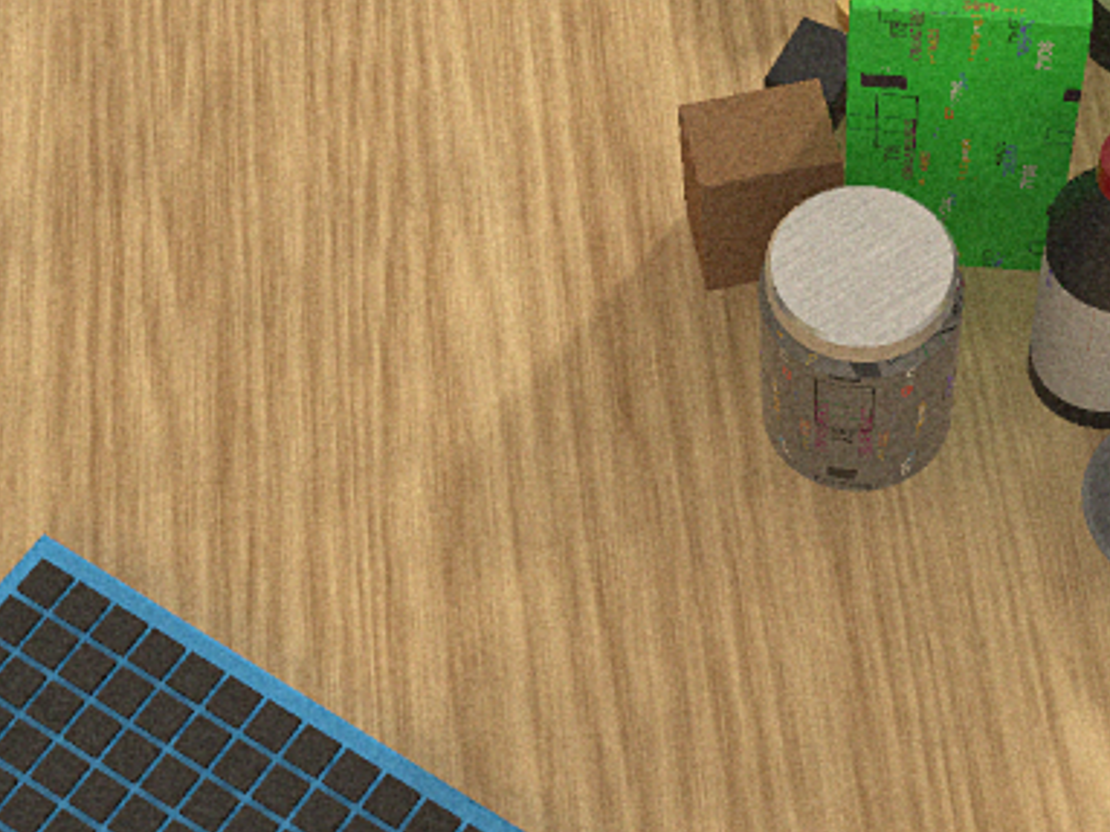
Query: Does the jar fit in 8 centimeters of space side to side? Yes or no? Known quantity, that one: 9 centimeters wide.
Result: no
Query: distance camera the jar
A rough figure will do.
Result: around 109 centimeters
